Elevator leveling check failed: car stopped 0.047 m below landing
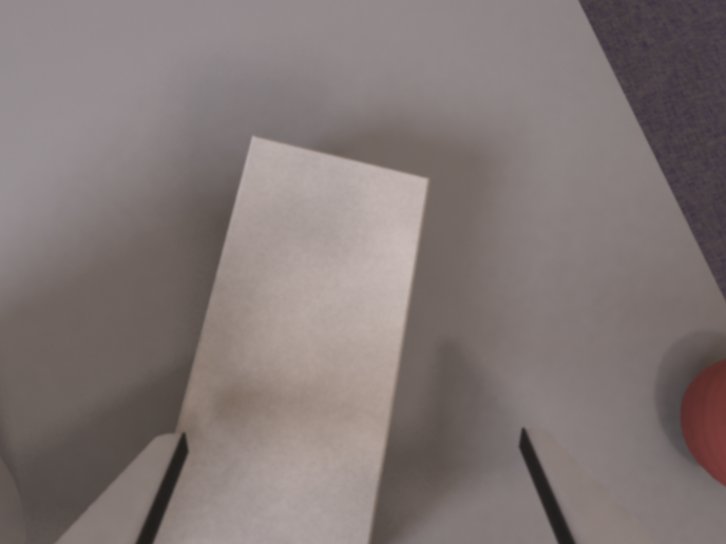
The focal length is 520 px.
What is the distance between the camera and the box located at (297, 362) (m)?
0.122 m
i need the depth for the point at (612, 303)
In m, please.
0.182 m
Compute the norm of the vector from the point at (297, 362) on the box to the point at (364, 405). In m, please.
0.019 m
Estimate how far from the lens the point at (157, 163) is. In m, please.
0.167 m
